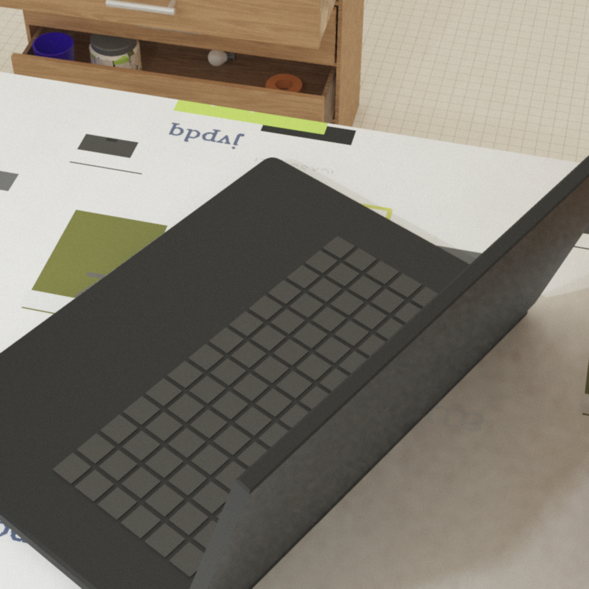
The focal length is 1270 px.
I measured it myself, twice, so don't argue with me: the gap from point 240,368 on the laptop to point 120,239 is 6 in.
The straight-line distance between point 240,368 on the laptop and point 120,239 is 6 in.
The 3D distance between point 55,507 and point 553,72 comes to 77 in.
